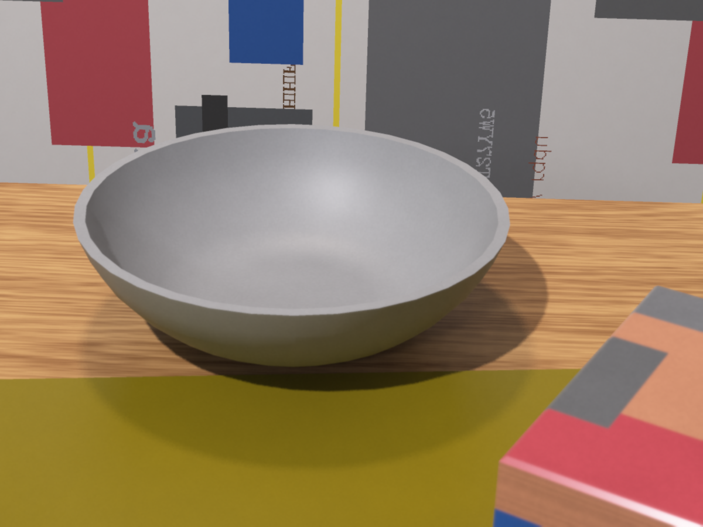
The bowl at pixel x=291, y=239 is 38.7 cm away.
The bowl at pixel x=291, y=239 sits 38.7 cm from the camera.
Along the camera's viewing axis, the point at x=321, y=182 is 39.3 cm out.
